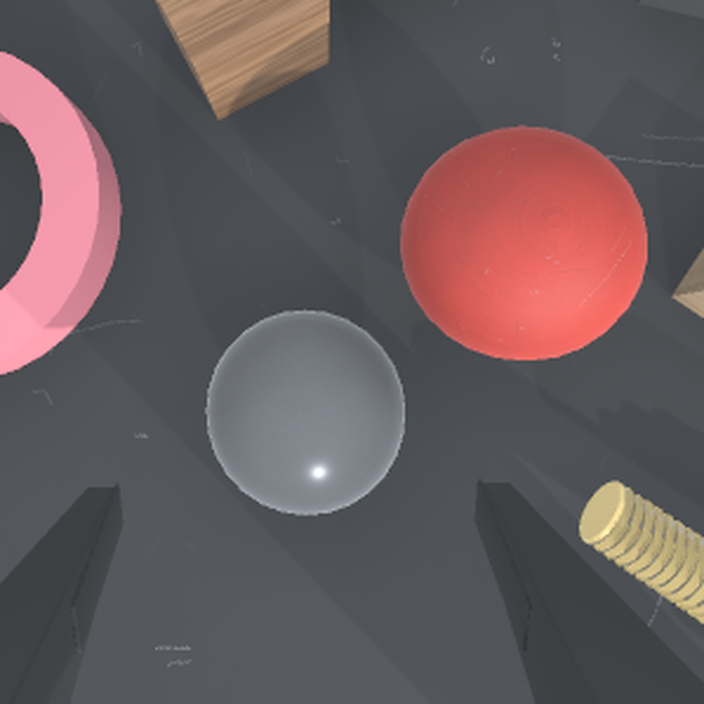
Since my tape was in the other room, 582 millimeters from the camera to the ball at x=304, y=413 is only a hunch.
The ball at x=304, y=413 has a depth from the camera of 178 millimeters.
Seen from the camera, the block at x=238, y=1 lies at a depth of 190 millimeters.
